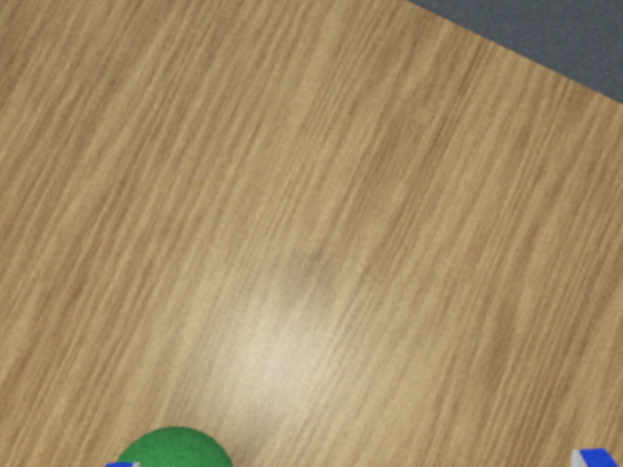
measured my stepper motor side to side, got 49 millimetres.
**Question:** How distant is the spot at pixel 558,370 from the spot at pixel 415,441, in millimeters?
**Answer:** 63 millimetres.

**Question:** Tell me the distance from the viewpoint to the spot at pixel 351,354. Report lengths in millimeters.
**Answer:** 254 millimetres.

